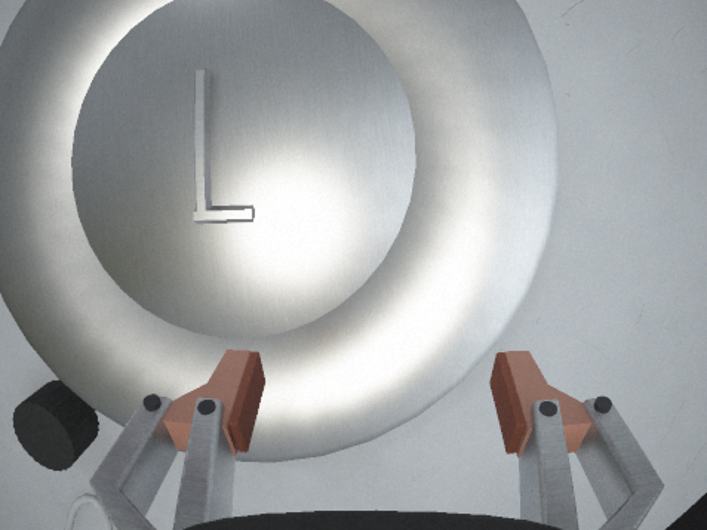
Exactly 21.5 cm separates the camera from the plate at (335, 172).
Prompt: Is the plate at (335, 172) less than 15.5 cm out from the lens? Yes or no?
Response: no

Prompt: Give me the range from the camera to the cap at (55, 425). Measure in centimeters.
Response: roughly 21.4 cm

